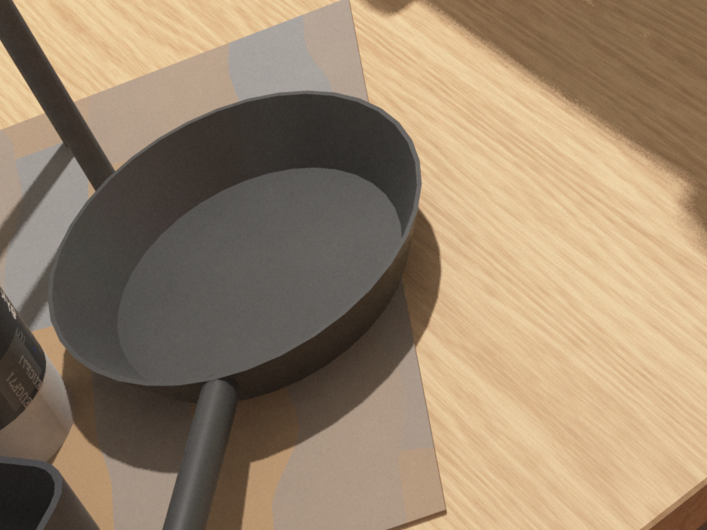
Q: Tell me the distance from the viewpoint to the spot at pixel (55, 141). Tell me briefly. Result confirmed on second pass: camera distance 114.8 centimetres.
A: According to the information above, 114.8 centimetres.
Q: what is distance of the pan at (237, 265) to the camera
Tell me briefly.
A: 102.2 centimetres from the camera.
